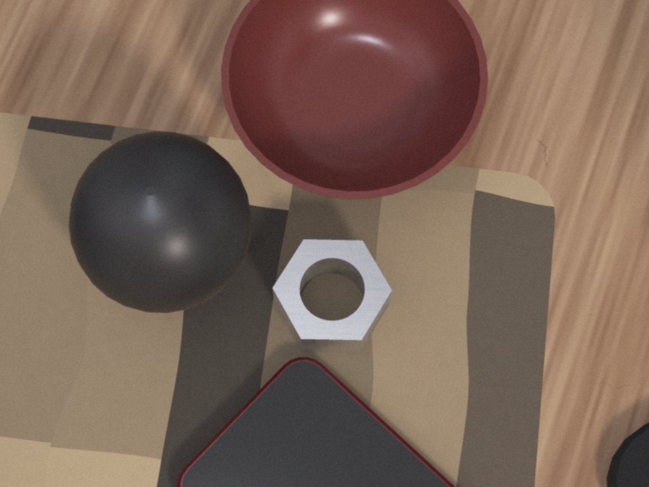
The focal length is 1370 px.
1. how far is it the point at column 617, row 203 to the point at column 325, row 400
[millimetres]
About 141 mm apart.
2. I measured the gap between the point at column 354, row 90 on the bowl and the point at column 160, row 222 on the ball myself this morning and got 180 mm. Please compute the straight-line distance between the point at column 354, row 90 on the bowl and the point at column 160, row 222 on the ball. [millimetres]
It comes to 180 mm.
